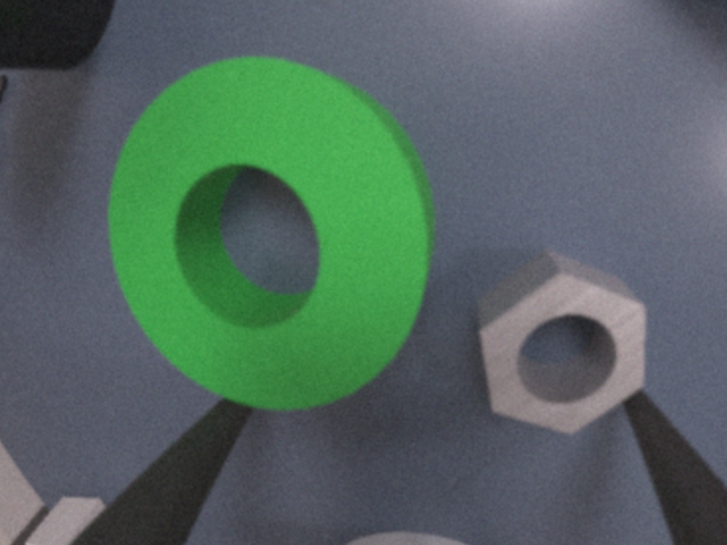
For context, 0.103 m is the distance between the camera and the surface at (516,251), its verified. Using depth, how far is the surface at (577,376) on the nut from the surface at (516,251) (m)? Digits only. 0.035
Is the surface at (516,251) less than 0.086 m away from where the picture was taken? No.
